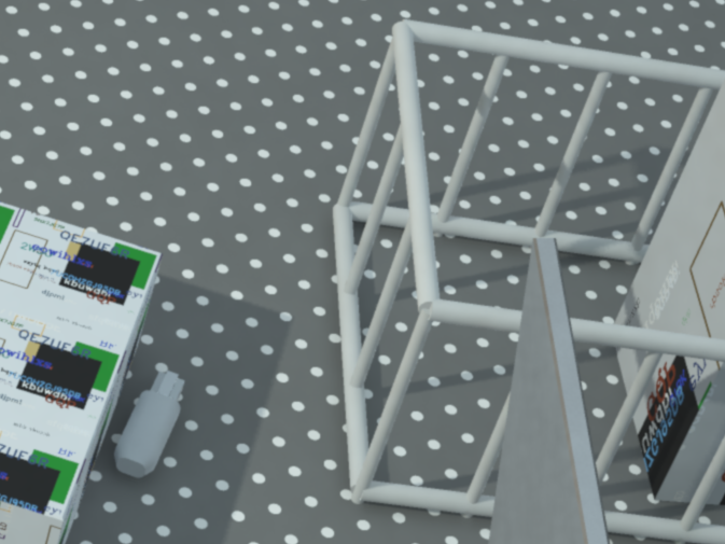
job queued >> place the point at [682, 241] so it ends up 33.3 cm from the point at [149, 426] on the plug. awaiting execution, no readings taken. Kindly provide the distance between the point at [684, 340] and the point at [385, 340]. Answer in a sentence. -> The 3D distance between the point at [684, 340] and the point at [385, 340] comes to 17.7 cm.
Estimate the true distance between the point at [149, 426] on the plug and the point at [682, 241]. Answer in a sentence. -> The vector from the point at [149, 426] on the plug to the point at [682, 241] has a length of 24.6 cm.
